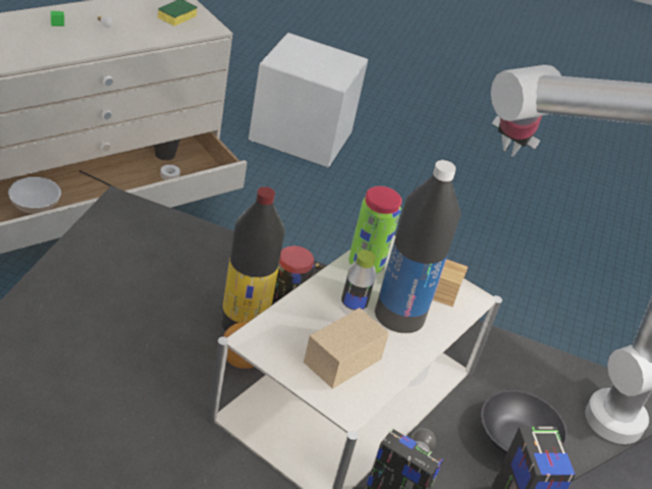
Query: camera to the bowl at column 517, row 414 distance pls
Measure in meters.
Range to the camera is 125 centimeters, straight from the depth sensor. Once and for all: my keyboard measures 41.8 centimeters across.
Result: 1.25
